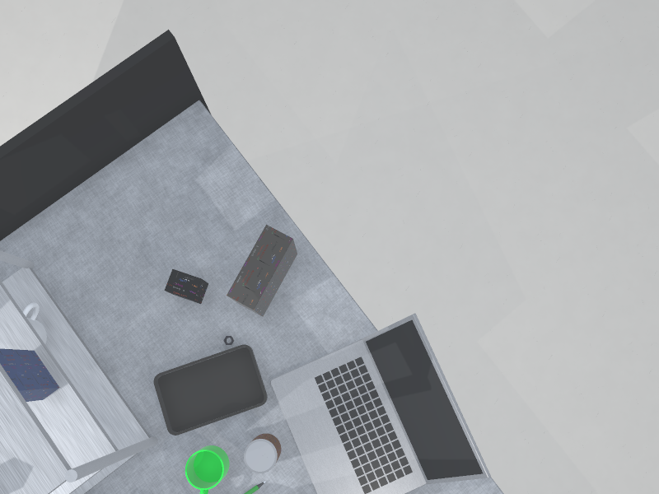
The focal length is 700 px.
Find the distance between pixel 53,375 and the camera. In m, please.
1.27m

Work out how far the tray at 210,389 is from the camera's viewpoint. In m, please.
1.5m

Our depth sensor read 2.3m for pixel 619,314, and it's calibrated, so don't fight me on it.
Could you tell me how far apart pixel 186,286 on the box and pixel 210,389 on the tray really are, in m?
0.25m

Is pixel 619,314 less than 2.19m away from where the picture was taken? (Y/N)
N

